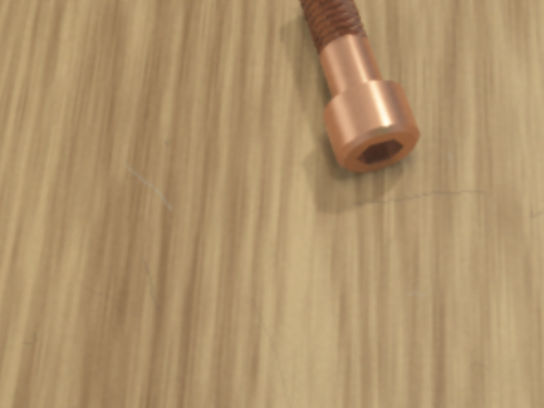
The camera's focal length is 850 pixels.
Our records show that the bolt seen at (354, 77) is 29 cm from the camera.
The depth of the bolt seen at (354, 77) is 29 cm.
